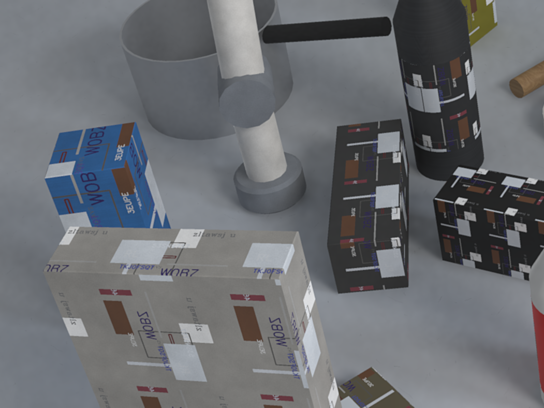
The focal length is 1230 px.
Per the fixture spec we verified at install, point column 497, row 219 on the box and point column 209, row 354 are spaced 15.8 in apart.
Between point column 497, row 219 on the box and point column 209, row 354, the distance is 15.8 in.
